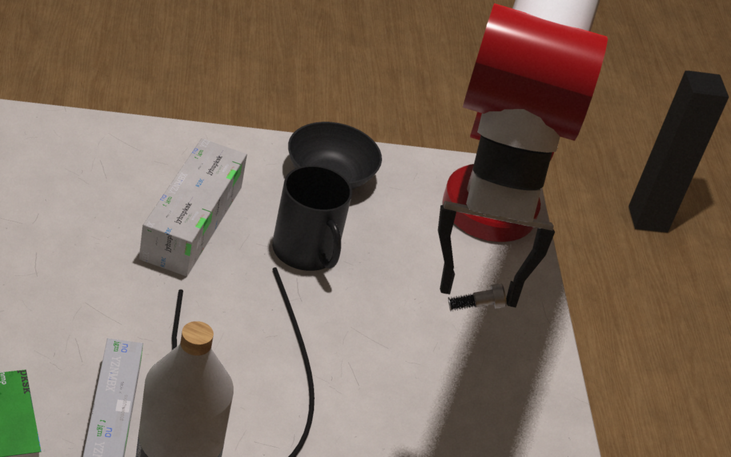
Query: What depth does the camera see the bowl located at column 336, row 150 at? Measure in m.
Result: 2.05 meters
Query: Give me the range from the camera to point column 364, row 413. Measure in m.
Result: 1.7 meters
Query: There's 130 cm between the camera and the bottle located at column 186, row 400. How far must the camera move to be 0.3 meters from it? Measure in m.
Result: 1 meter
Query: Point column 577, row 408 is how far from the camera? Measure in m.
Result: 1.72 meters
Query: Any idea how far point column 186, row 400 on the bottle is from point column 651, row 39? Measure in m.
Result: 2.73 meters
